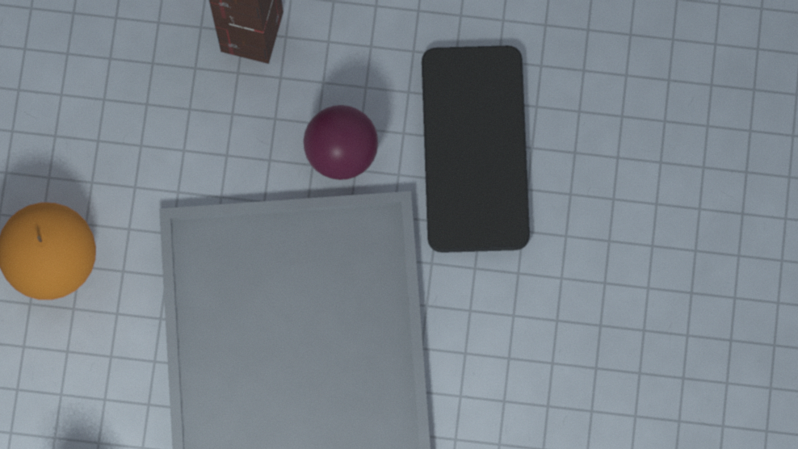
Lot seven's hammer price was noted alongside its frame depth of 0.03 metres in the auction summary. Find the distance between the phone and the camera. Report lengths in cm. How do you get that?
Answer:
Real size ≈ 7.8 cm
Opposite edges: (424, 150), (526, 147)
Apparent size = sqrt((526 - 424)^2 + (150 - 147)^2) = 102 px
Focal length ≈ 2700 px
Depth = focal length * real size / apparent size = 2700 * 7.8 / 102 = 206.5 cm
